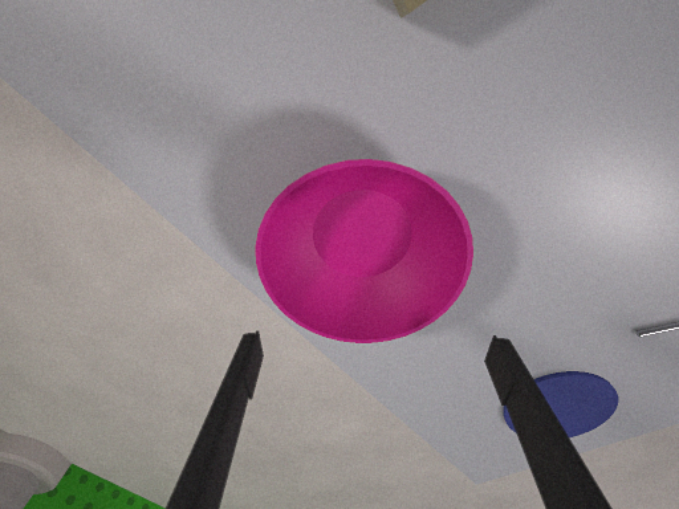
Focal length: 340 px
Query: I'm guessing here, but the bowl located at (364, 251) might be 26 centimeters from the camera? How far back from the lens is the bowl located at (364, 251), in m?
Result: 0.222
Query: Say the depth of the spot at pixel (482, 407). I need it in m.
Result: 0.307
